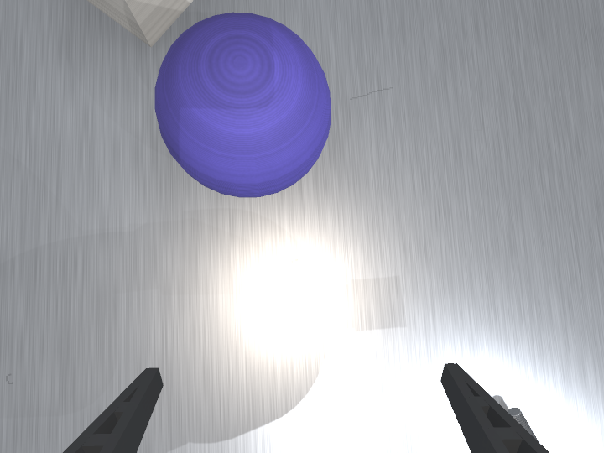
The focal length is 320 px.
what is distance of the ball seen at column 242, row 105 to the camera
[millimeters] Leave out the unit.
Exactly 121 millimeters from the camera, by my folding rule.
121
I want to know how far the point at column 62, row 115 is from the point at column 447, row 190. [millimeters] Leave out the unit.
249
